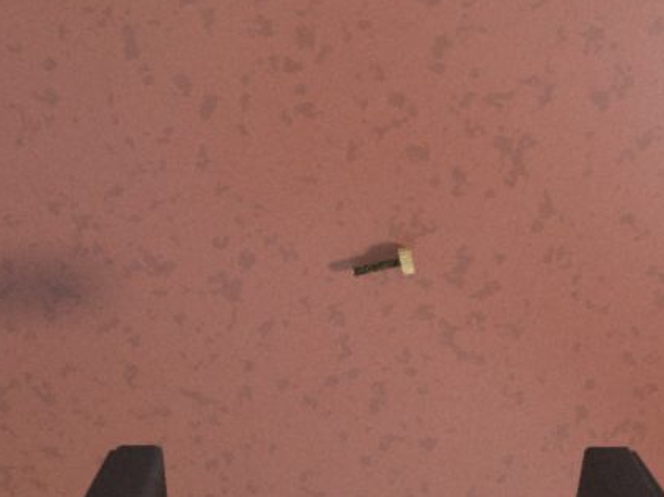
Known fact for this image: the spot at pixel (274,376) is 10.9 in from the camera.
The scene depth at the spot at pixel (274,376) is 10.9 in.
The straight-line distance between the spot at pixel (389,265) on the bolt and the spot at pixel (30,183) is 5.1 in.
